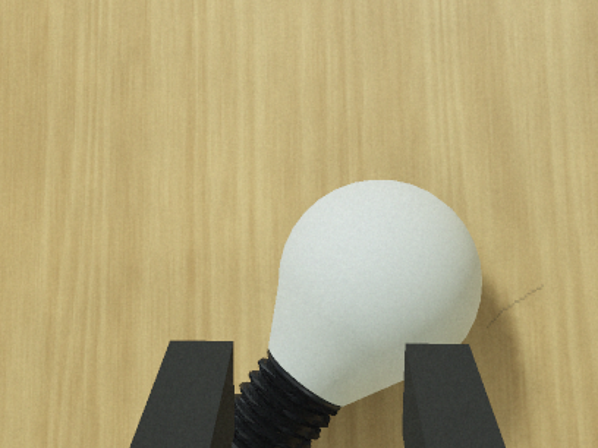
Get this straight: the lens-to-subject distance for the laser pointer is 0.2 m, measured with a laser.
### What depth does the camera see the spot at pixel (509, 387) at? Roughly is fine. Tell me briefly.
Roughly 0.28 m.

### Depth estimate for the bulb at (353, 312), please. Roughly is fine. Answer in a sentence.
The depth is 0.24 m.

